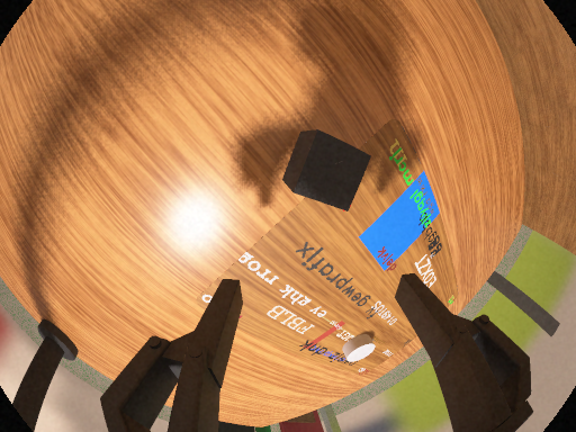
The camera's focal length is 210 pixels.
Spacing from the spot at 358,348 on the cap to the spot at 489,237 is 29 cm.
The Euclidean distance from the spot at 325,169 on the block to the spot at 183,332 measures 20.4 cm.
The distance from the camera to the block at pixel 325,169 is 10.5 cm.
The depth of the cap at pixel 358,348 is 21 cm.
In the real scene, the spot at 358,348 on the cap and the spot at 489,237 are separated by 29 cm, point to point.
